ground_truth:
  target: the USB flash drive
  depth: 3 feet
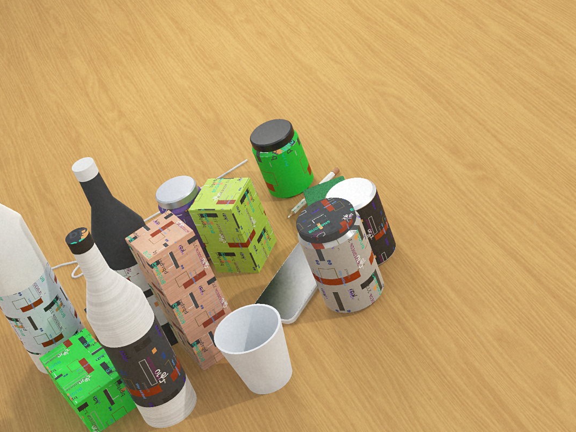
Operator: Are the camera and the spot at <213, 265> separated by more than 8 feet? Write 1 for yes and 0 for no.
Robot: 0
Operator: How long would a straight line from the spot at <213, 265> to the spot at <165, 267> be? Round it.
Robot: 1 foot
